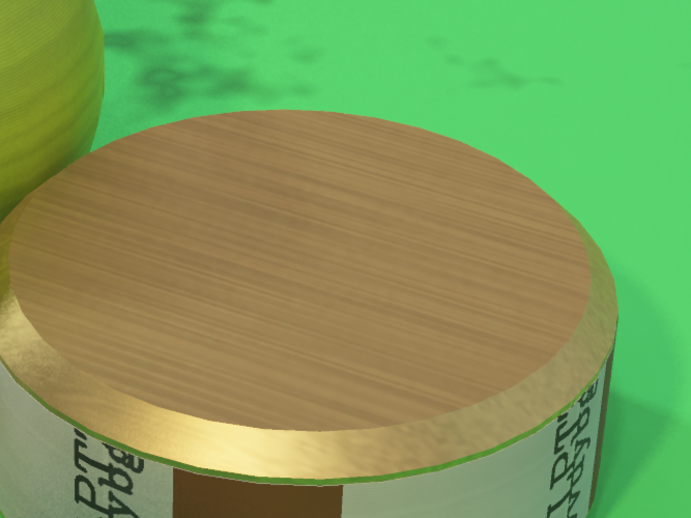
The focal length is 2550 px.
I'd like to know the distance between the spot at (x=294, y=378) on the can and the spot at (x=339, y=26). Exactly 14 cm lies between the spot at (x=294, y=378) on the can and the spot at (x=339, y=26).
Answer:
14 cm
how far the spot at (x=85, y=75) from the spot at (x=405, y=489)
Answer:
7.6 cm
